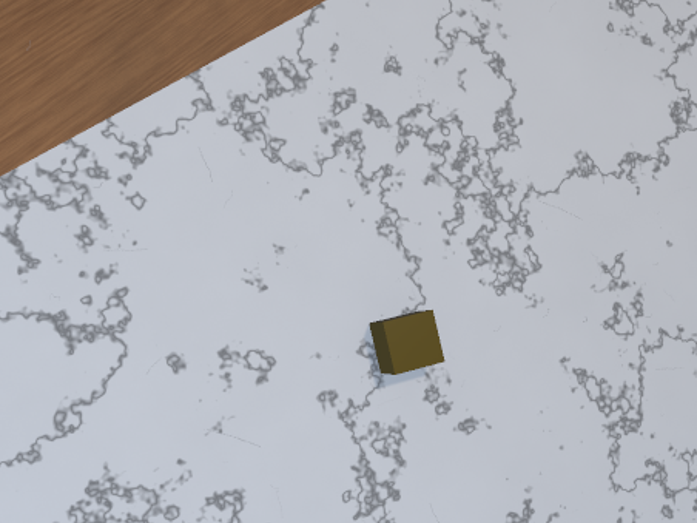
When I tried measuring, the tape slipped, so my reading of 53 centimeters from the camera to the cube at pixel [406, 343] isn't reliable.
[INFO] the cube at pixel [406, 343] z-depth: 38.1 centimeters
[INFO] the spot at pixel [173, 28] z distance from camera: 39.6 centimeters
